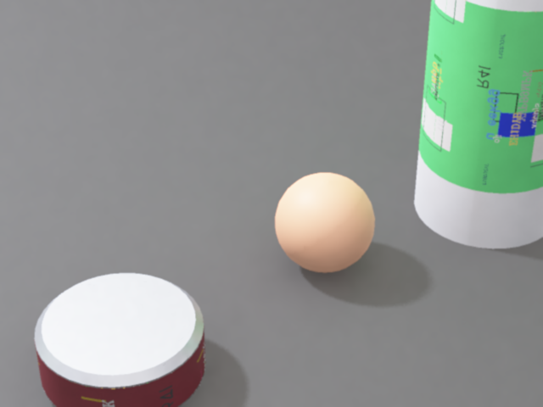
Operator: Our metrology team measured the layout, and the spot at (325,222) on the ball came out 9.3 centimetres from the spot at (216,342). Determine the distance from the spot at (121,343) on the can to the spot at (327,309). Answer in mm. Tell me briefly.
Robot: I get 137 millimeters.
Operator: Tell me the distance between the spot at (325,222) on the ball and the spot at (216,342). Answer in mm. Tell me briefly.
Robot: Using the given value, 93 millimeters.
